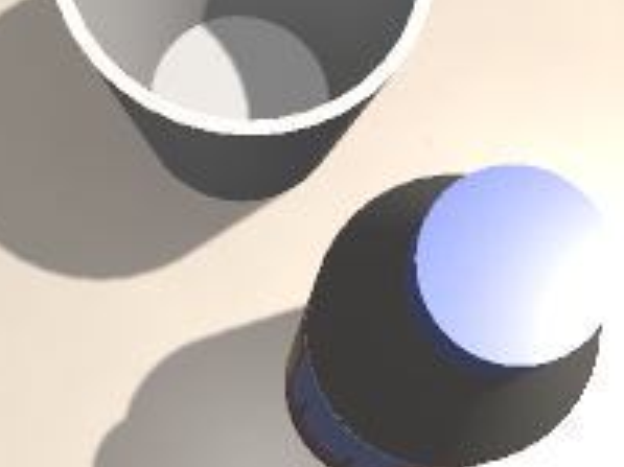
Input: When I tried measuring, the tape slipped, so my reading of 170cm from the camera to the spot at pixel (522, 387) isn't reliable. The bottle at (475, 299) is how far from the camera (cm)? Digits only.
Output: 19.2
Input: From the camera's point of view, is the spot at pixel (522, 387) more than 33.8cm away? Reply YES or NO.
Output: NO
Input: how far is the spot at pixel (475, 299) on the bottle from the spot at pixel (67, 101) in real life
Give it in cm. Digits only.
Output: 20.1
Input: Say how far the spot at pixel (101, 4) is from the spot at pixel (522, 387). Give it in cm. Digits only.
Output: 14.1
